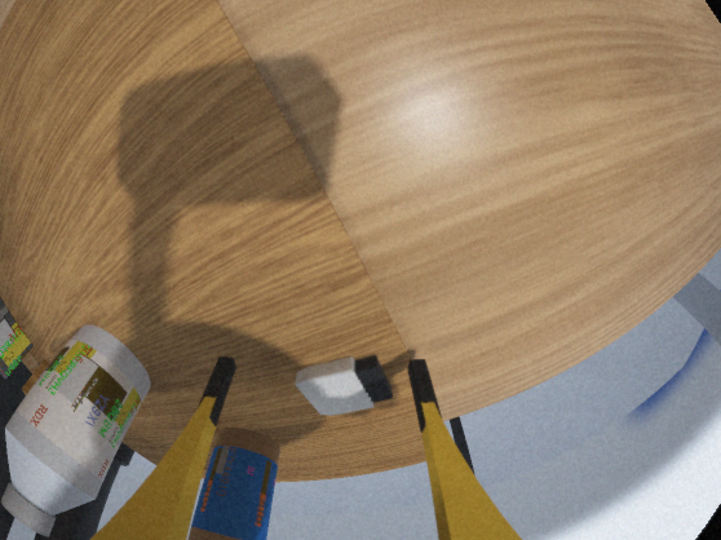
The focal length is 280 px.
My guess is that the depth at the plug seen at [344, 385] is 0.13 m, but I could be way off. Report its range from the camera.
0.114 m
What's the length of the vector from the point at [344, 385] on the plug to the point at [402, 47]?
0.127 m
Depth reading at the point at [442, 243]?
0.095 m
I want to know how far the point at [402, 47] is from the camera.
0.063 m
